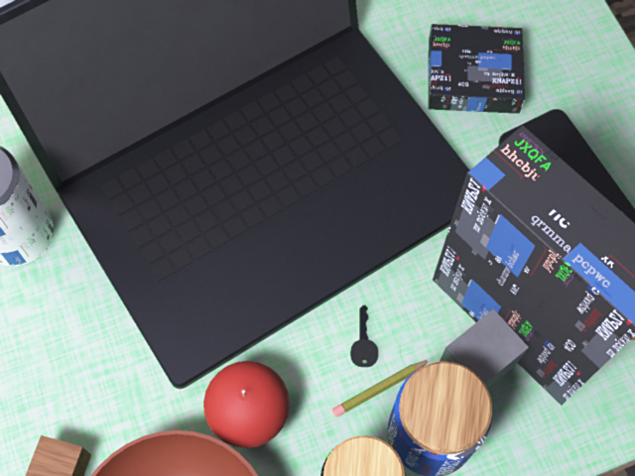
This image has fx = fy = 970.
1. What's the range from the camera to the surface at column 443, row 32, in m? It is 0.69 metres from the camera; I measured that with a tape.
0.69 metres
